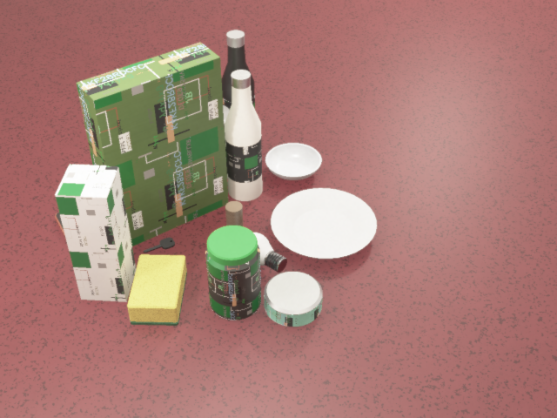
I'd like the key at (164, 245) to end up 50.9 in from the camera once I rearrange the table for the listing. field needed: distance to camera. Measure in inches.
around 47.8 in
